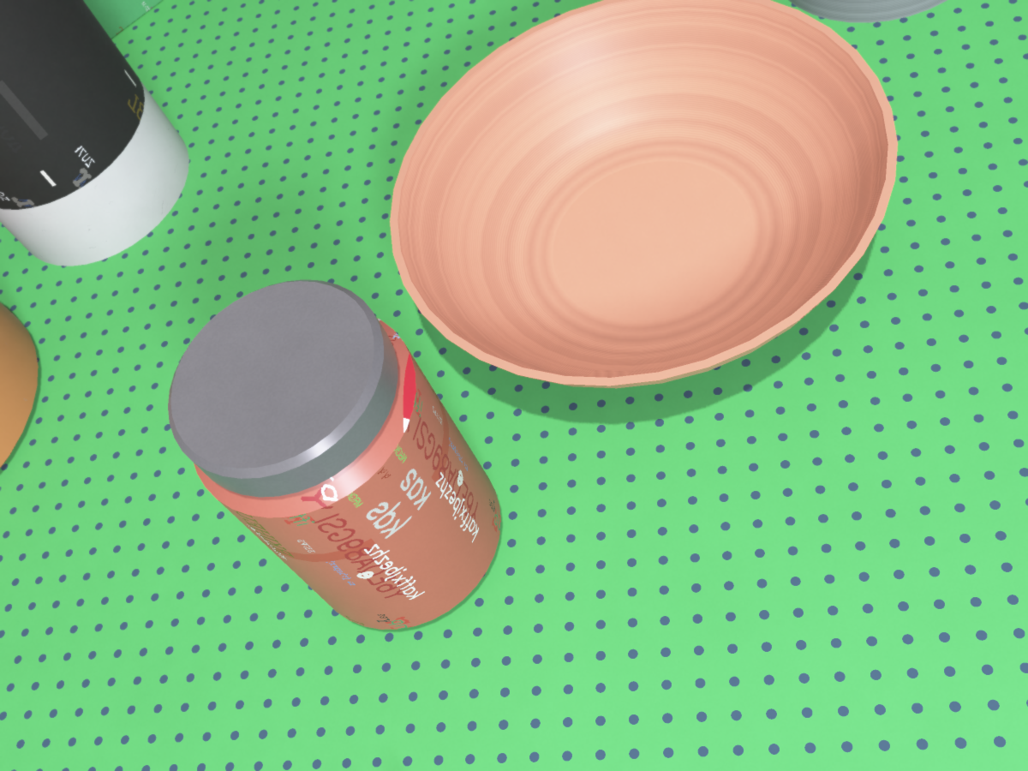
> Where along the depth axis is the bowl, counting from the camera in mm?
About 471 mm
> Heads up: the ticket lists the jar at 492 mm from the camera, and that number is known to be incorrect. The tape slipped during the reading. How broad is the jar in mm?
About 66 mm
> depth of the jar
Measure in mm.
About 316 mm
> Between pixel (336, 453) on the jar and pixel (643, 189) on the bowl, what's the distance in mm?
About 205 mm
